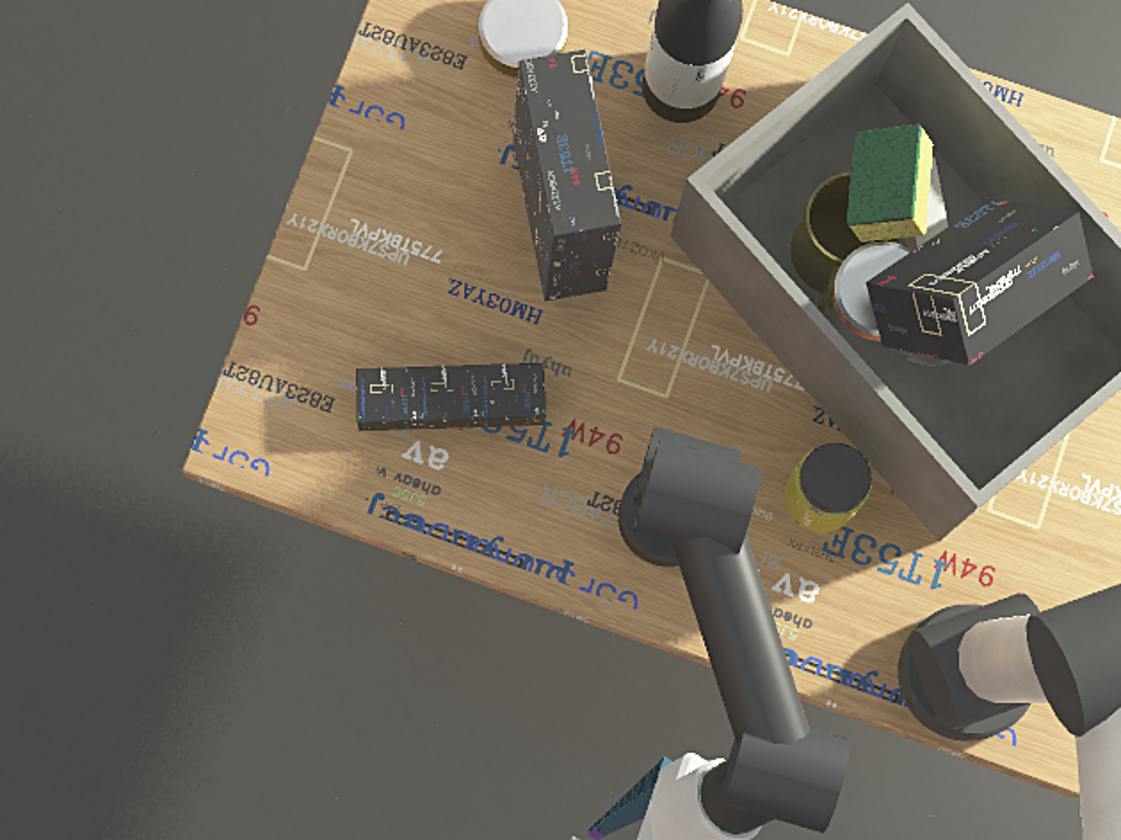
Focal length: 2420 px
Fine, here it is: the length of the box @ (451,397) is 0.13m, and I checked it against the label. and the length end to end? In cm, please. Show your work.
Real size ≈ 13.0 cm (as stated)
So the length is 13.0 cm.
